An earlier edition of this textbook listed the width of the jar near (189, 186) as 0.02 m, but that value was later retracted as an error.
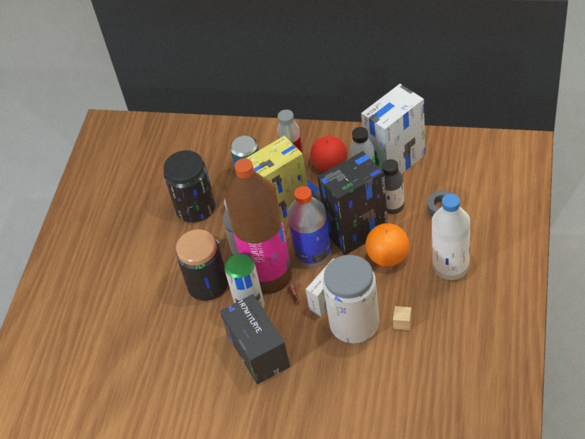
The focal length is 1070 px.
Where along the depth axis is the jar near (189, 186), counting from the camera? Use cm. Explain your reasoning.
Physical span: about 8.0 cm
Endpoints: (169, 192), (209, 179)
Span in the image = sqrt((209 - 169)^2 + (192 - 179)^2) = 42 px
Depth = focal length * physical span / span in the image = 1070 * 8.0 / 42 = 203.8 cm
